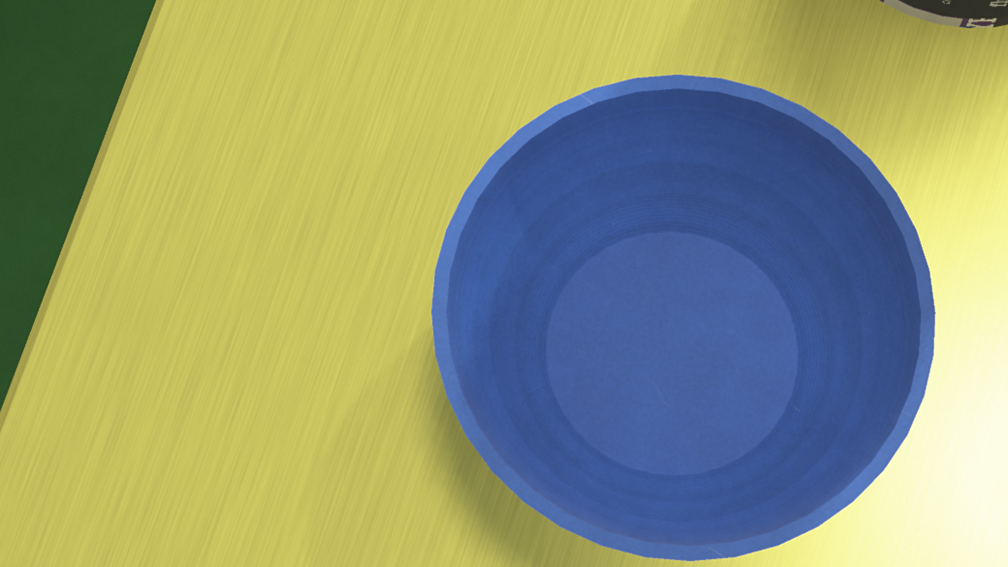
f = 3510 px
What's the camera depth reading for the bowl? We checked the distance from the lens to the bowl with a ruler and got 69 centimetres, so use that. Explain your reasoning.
Depth = 69.0 cm (as stated)
There's nothing to calculate: the depth is 69.0 cm.
